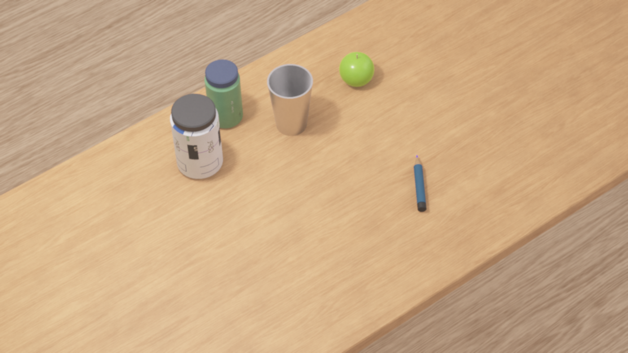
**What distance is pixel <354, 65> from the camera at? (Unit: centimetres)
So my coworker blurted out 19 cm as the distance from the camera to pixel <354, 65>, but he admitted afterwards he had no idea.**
about 230 centimeters

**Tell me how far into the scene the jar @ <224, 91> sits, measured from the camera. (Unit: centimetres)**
about 220 centimeters

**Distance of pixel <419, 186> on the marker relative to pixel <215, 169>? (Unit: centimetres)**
about 35 centimeters

